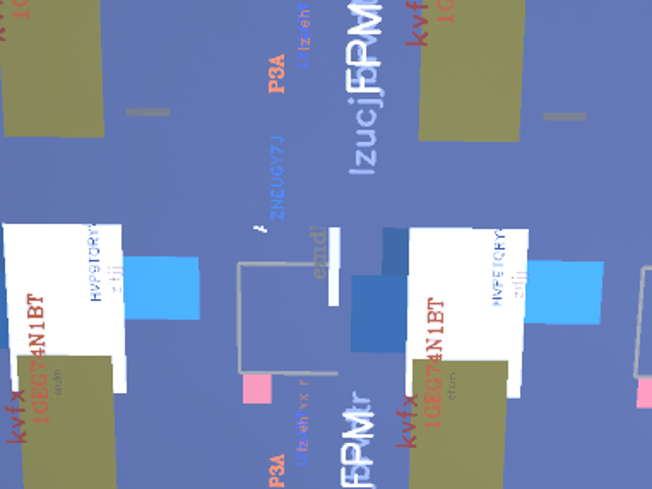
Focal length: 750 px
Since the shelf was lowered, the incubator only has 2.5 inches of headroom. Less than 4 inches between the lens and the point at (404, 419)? No.
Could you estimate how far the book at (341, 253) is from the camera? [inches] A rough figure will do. 5
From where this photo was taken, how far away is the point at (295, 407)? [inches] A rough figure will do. 5
